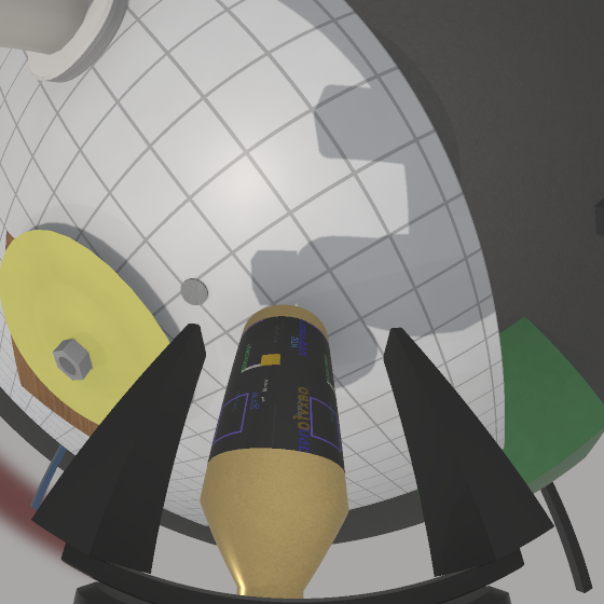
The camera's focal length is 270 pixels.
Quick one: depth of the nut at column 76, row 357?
19.5 centimetres
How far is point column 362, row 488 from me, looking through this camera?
36.1 centimetres
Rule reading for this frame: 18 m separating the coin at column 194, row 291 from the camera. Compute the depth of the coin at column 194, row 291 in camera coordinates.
18 m can't be right. It looks like about 18.1 centimetres.
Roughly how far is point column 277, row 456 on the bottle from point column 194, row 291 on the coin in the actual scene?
13.1 centimetres
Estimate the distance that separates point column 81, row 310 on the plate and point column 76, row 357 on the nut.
5.2 centimetres
